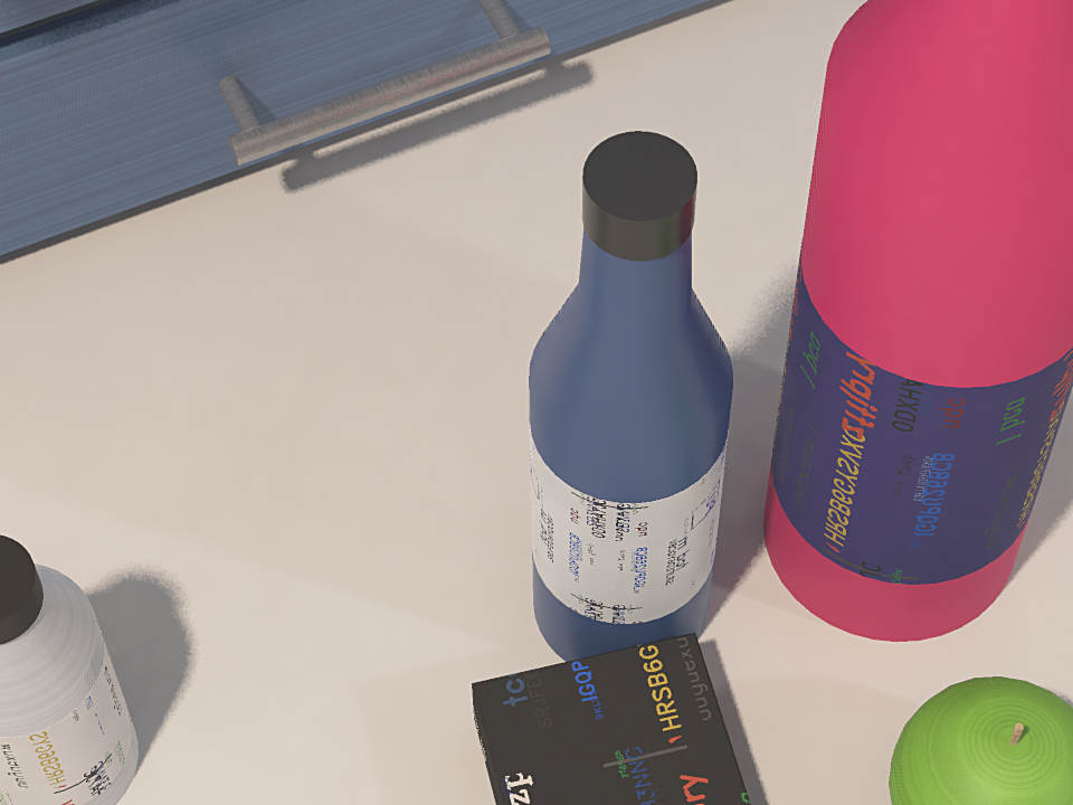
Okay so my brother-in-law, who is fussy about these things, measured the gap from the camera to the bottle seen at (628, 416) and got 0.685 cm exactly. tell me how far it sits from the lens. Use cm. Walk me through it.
0.685 cm can't be right, so I'll go by the picture.
Physical size ≈ 5.9 cm
Opposite edges: (529, 396), (731, 396)
Size in pixels = 731 − 529 = 202 px
Focal length ≈ 2360 px
Distance from the camera = focal length × physical size ÷ size in pixels = 2360 × 5.9 ÷ 202 = 68.9 cm
